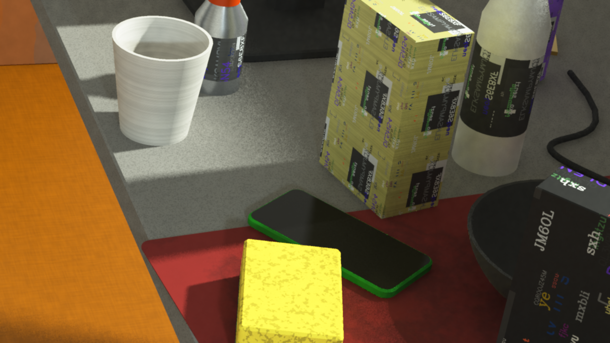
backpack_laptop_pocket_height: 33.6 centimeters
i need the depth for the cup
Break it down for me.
Physical span ≈ 7.3 cm
Edge pixels: (116, 84), (203, 76)
Span in pixels = √((203 - 116)² + (84 - 76)²) = 87 px
Focal length ≈ 1470 px
Depth = focal length · physical span / span in pixels = 1470 · 7.3 / 87 = 123.3 cm
